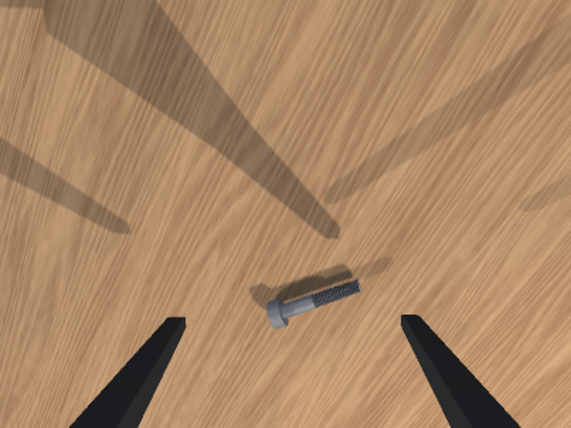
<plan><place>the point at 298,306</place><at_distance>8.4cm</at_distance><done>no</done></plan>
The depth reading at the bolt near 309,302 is 17.9cm.
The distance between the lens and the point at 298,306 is 18cm.
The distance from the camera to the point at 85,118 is 16.8cm.
